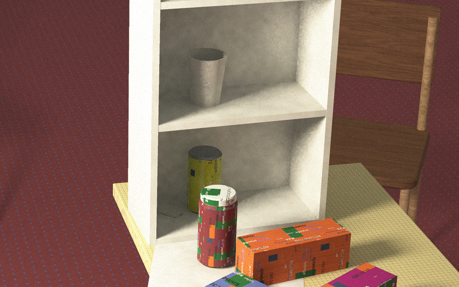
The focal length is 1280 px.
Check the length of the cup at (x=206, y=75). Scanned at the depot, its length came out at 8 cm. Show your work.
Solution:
Physical span ≈ 8.0 cm (from the question)
So the length is 8.0 cm.
